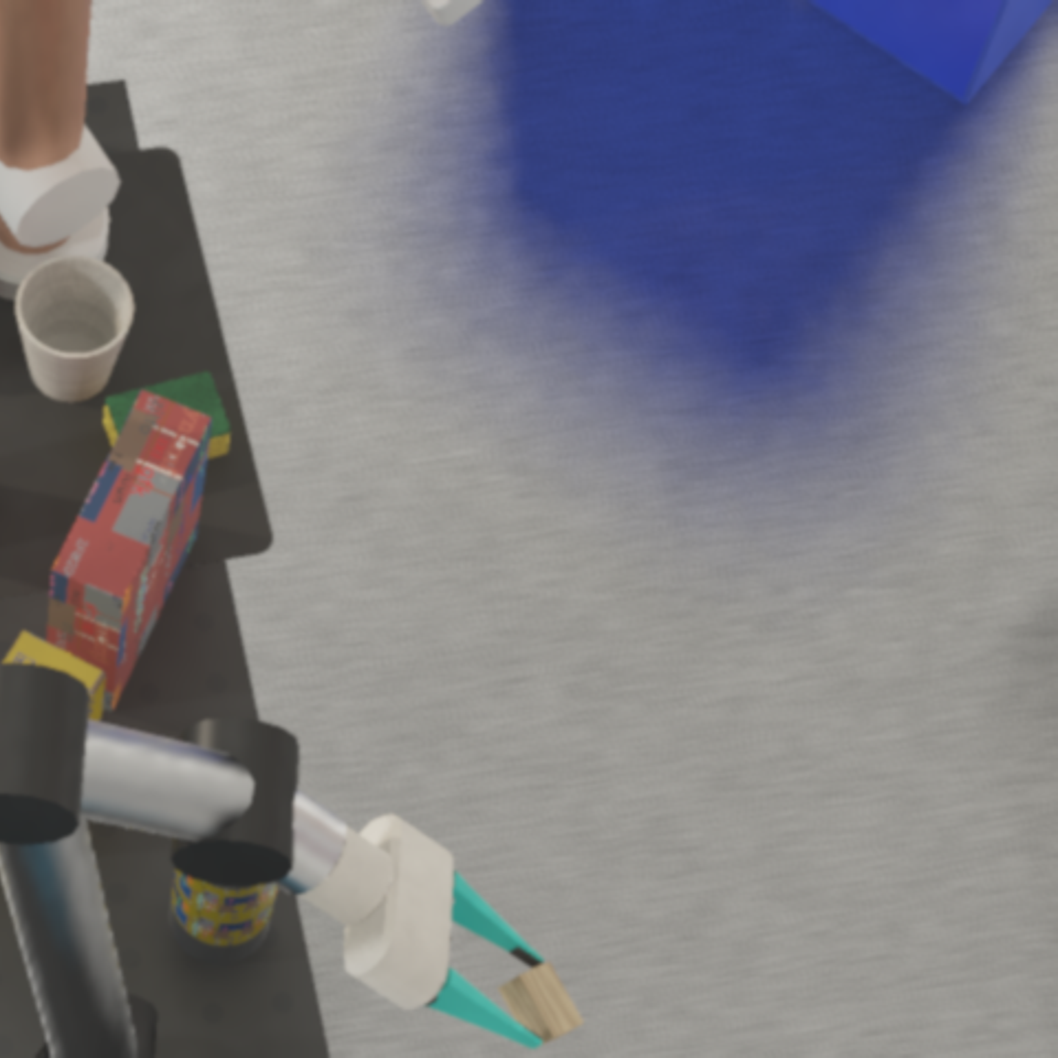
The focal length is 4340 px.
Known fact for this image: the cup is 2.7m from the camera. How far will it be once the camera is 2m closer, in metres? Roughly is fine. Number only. 0.7
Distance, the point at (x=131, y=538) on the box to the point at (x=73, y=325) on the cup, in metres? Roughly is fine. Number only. 0.3
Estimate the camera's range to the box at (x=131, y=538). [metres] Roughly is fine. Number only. 2.5
